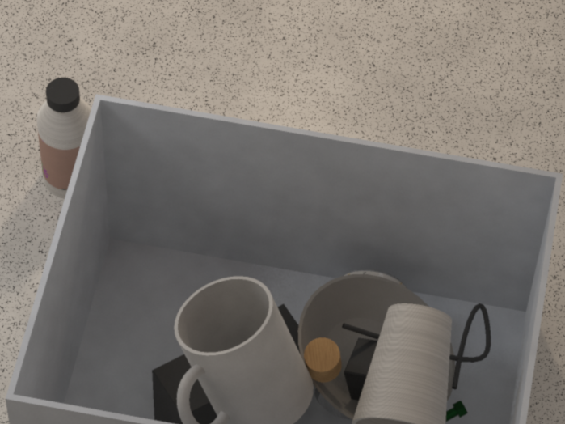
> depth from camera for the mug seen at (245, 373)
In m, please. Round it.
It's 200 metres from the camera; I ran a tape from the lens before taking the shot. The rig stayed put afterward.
It looks closer to 1.8 metres, so I'd double-check that 200 metres.
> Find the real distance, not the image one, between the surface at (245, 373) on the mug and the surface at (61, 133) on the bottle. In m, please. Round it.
approx. 0.4 metres
